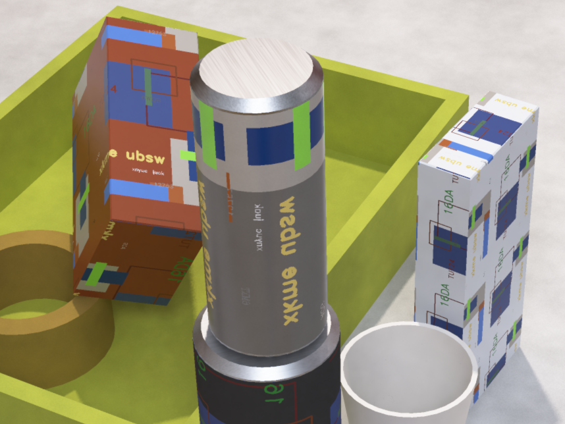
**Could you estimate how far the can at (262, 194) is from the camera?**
~629 millimeters.

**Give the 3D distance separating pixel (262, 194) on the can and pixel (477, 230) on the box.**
~292 millimeters.

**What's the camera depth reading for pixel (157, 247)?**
~959 millimeters.

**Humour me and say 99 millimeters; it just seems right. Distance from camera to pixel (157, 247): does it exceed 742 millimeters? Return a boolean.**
True

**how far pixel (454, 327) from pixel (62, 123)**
~404 millimeters.

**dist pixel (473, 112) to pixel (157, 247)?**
~208 millimeters.

